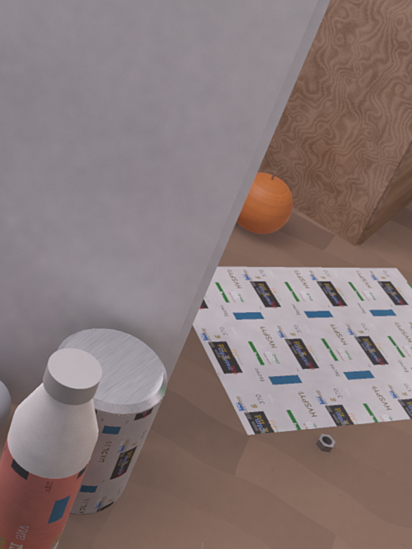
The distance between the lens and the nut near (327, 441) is 700 mm.
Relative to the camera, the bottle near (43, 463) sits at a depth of 462 mm.
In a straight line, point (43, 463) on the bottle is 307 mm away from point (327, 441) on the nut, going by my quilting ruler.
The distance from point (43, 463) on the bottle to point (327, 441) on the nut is 307 mm.
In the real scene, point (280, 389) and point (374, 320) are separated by 177 mm, point to point.
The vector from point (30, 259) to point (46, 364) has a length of 91 mm.
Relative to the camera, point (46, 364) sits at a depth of 598 mm.
